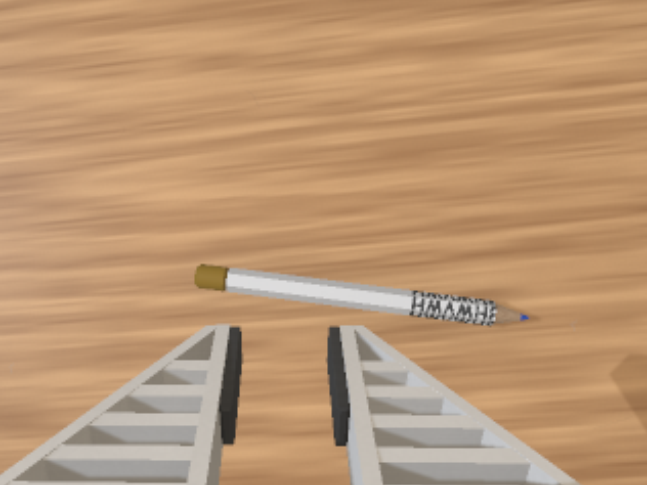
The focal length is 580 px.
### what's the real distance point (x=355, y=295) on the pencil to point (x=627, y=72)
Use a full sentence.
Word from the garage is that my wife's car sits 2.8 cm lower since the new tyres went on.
A string stretched from point (x=355, y=295) on the pencil to point (x=627, y=72) would measure 11 cm.

